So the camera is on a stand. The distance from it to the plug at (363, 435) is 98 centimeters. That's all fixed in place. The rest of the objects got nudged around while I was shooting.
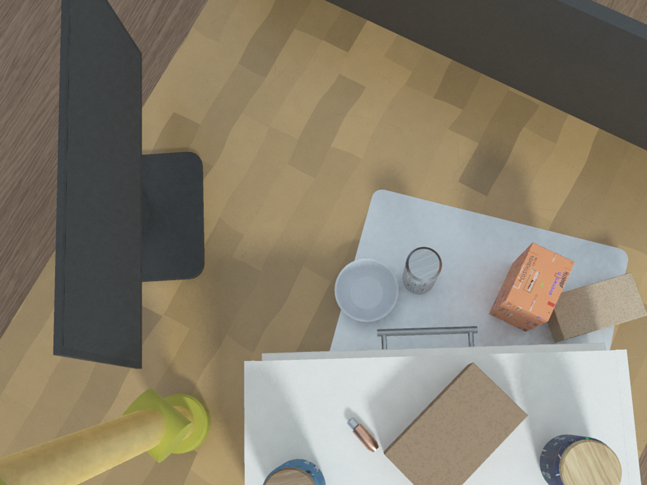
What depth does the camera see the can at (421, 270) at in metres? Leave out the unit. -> 1.068
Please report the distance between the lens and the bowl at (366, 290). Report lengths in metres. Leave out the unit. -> 1.19
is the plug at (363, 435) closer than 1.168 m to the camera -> yes
